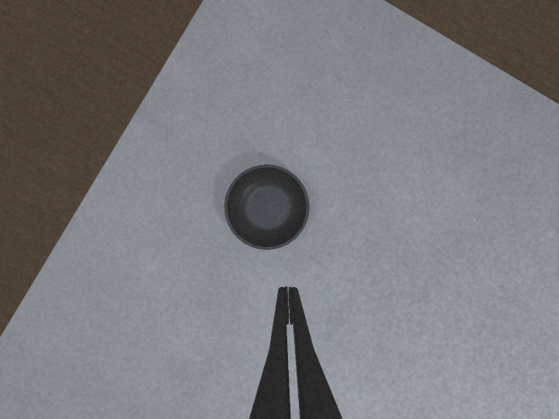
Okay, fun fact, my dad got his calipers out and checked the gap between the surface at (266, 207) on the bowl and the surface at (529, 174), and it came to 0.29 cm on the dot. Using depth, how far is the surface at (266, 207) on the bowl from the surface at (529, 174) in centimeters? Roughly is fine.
0.29 cm can't be right. It looks like about 28 cm.

